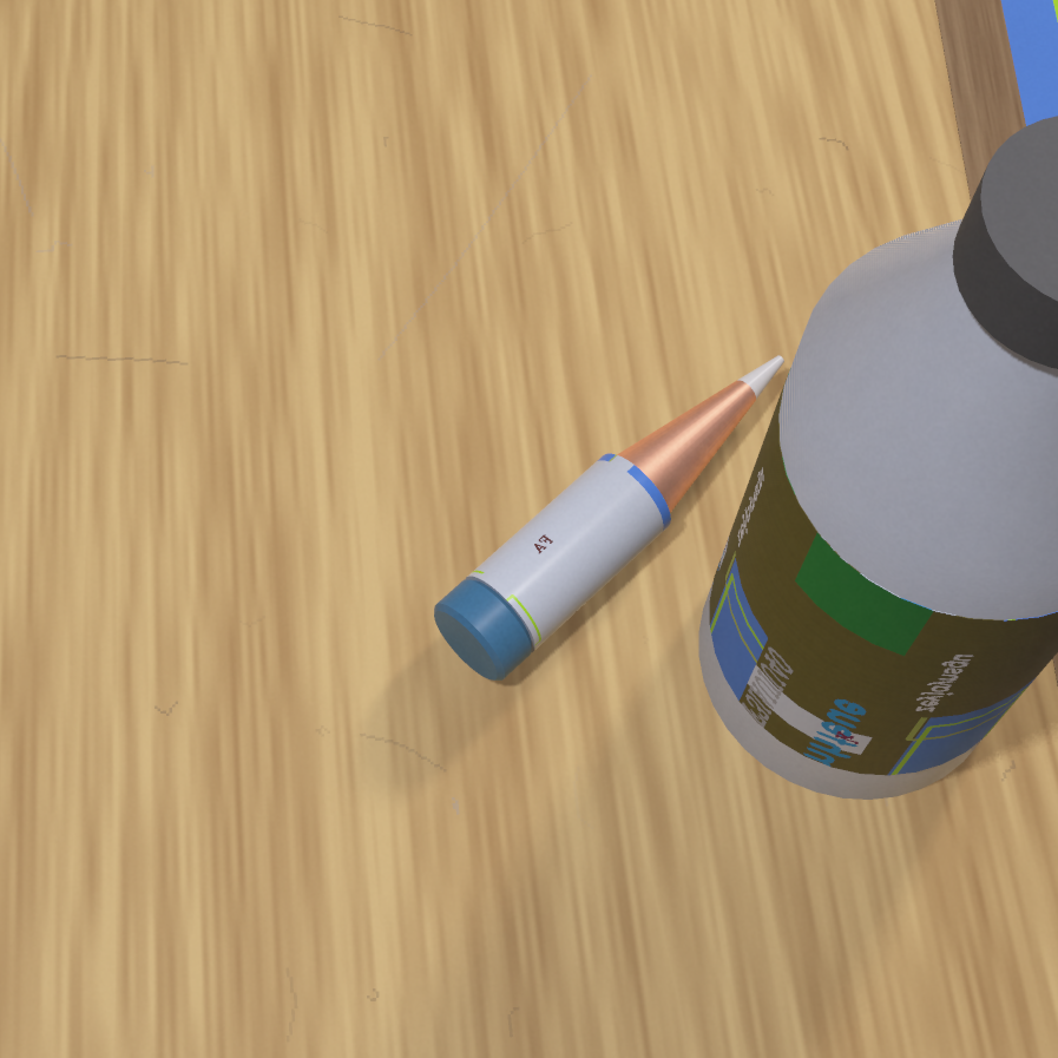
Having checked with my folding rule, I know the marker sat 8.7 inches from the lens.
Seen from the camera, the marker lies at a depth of 8.7 inches.
